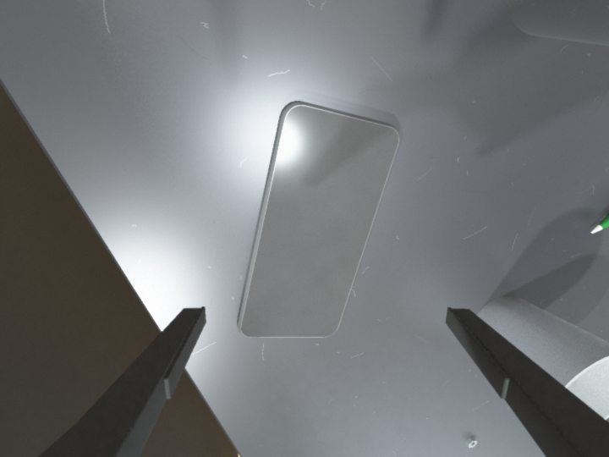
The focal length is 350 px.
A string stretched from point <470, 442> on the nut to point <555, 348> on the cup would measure 20.1 centimetres.
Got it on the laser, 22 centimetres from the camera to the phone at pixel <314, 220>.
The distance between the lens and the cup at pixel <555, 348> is 25.3 centimetres.
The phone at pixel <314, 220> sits 22 centimetres from the camera.
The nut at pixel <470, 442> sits 39.8 centimetres from the camera.
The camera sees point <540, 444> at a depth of 8.1 centimetres.
